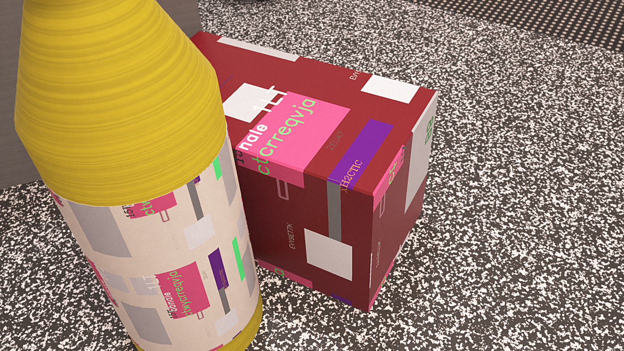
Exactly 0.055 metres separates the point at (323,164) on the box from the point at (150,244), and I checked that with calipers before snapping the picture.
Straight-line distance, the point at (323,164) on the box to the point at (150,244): 0.055 metres.
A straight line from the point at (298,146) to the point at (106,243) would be 0.063 metres long.
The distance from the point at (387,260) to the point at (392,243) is 0.007 metres.
